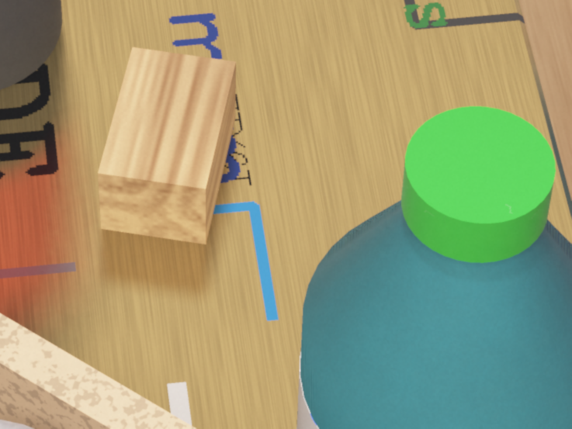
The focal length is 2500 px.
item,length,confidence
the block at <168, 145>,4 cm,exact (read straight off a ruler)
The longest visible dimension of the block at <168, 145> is 4 cm.
